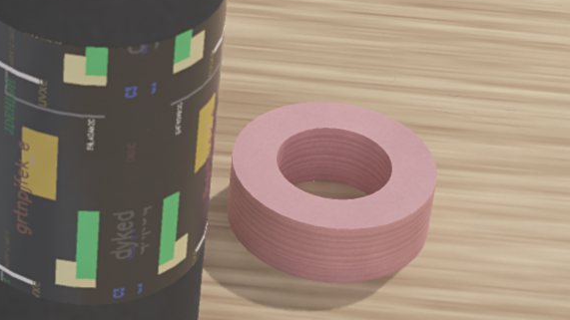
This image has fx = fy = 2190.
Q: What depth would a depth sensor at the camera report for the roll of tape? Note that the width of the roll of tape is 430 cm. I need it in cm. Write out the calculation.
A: 430 cm can't be right, so I'll go by the picture.
Actual span: about 5.5 cm
Opposite edges: (229, 176), (431, 207)
Span in pixels = sqrt((431 - 229)^2 + (207 - 176)^2) = 204 px
Depth = focal length * actual span / span in pixels = 2190 * 5.5 / 204 = 59.0 cm
